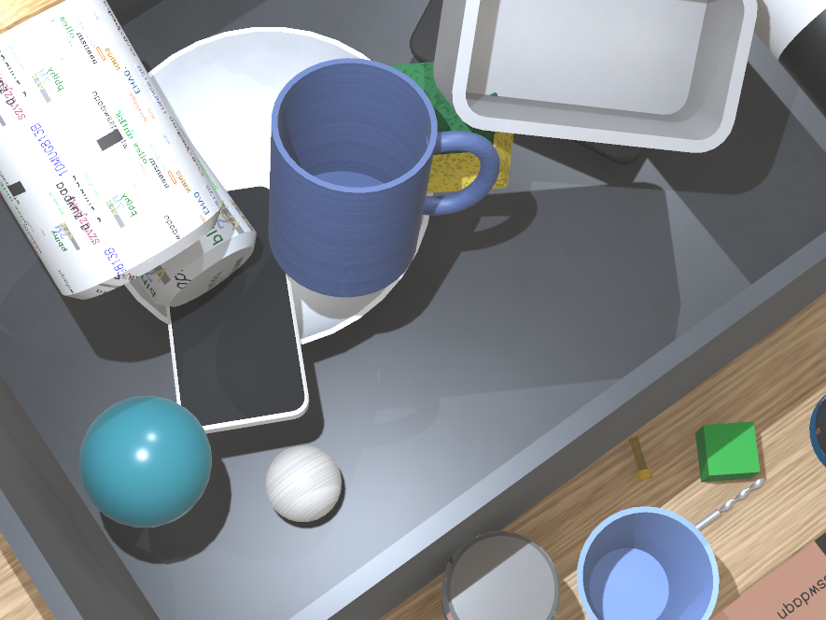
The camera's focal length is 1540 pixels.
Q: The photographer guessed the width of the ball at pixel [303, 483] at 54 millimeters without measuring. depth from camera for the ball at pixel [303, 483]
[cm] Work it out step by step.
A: True span ≈ 4.2 cm
Edges: (265, 483), (341, 483)
Apparent span = 341 − 265 = 76 px
Depth = focal length × true span ÷ apparent span = 1540 × 4.2 ÷ 76 = 85.1 cm
